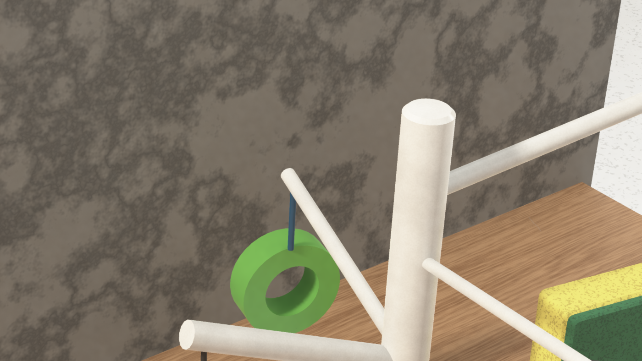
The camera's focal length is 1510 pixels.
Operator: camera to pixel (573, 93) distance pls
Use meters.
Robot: 1.114
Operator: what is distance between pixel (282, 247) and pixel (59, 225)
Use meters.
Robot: 0.135
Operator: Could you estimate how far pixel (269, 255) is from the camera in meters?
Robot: 0.805
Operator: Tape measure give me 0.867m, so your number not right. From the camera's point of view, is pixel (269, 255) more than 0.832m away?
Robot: Yep.
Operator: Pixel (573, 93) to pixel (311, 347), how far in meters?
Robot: 0.542
